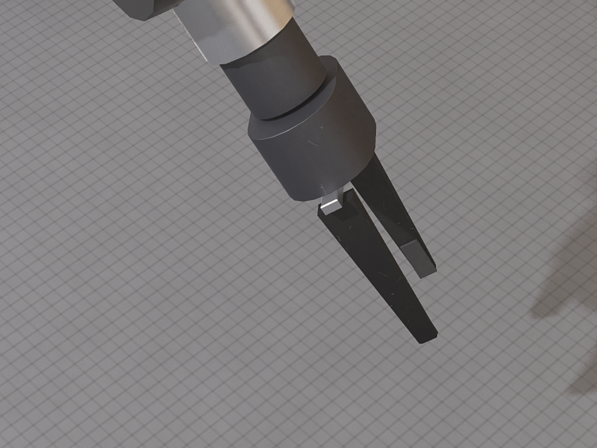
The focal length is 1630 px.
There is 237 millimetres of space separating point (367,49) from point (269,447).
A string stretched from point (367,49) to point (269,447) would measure 237 millimetres.
